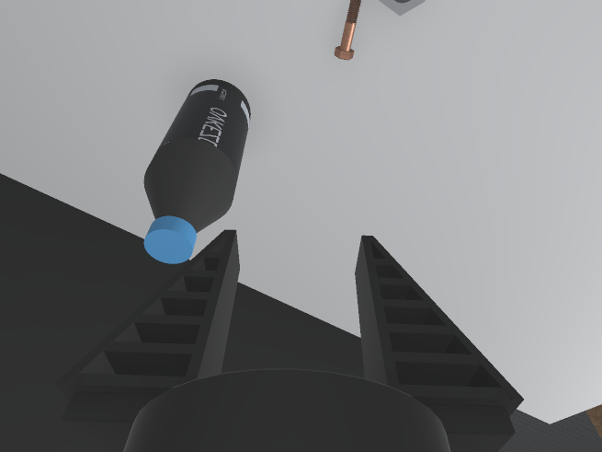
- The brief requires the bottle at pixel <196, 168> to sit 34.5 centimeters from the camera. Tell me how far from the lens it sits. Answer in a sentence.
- It's 26.9 centimeters away.
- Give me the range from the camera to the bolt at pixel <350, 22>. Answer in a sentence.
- That's 33.8 centimeters.
